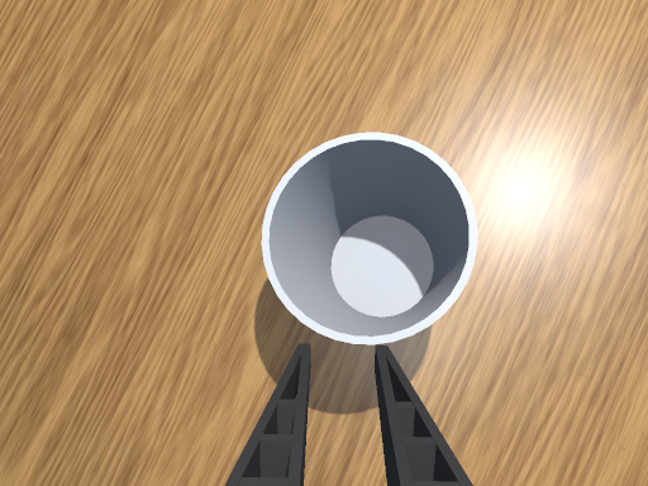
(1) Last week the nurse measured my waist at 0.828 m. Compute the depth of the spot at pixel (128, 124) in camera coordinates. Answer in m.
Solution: Around 0.35 m
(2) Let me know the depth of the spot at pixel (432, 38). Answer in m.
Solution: Around 0.33 m
